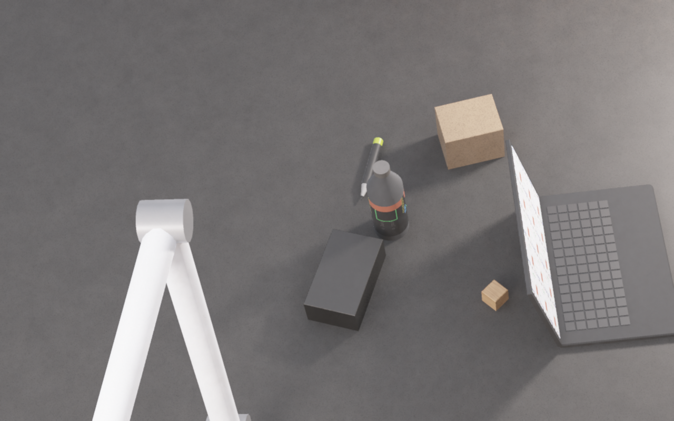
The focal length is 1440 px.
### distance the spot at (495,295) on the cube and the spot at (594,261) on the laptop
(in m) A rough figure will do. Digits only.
0.2

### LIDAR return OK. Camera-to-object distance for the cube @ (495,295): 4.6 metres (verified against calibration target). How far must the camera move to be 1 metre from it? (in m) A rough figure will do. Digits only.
3.6

